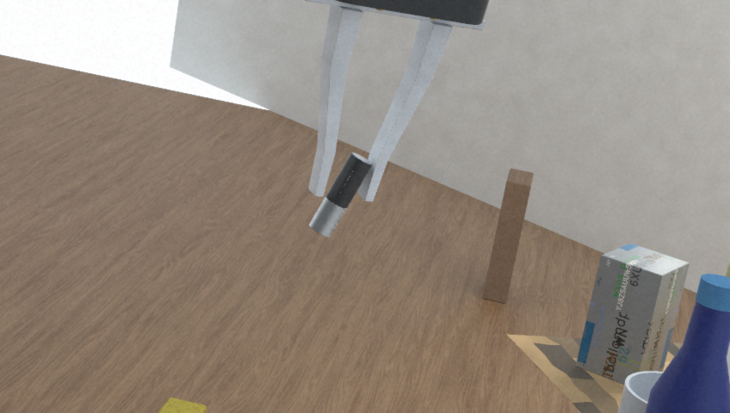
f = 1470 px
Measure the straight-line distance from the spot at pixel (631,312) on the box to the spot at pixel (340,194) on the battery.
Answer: ~659 mm
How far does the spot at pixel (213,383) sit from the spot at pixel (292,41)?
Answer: ~2752 mm
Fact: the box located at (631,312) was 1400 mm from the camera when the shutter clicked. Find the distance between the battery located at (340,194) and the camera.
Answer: ~827 mm
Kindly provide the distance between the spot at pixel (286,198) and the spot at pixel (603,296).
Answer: ~3266 mm
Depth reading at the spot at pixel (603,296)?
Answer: ~1413 mm
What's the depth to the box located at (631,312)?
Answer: 1400 mm
